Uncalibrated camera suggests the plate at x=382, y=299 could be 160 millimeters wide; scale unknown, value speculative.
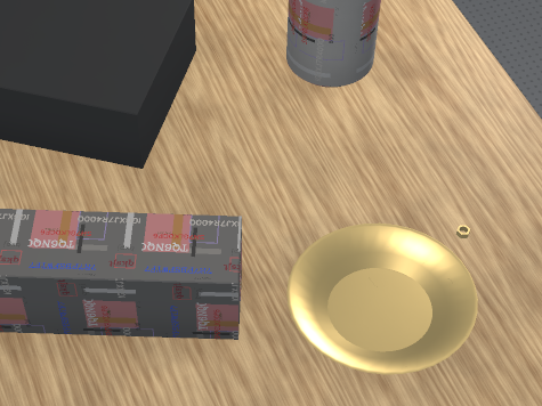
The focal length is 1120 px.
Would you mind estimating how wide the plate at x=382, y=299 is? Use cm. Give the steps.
Distance ≈ 83.5 cm
Edge pixels: (288, 299), (477, 299)
Span in pixels = 477 - 288 = 189 px
Physical span = distance × span in pixels / focal length = 83.5 × 189 / 1120 = 14.1 cm
